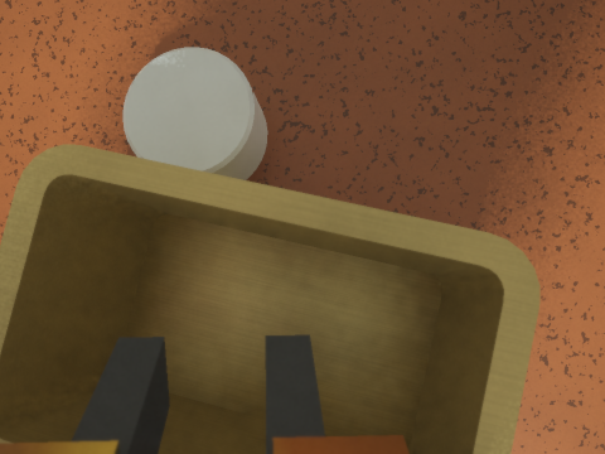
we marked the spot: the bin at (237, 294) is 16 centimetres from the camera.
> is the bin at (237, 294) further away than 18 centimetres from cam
Nope
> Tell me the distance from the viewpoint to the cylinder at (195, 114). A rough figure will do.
14 centimetres
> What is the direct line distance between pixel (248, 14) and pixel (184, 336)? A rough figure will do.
10 centimetres
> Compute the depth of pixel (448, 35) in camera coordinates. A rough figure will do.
17 centimetres
